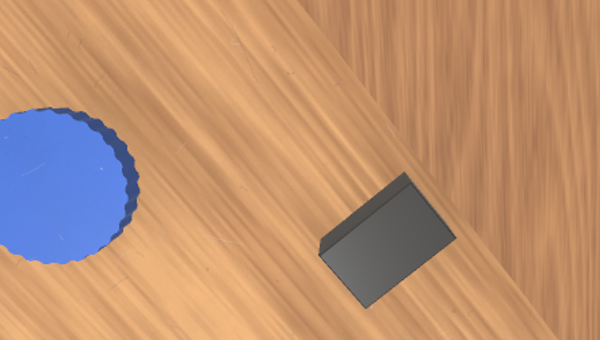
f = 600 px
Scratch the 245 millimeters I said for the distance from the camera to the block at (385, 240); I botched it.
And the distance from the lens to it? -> 226 millimeters or so.
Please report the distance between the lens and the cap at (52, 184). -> Somewhere near 243 millimeters.
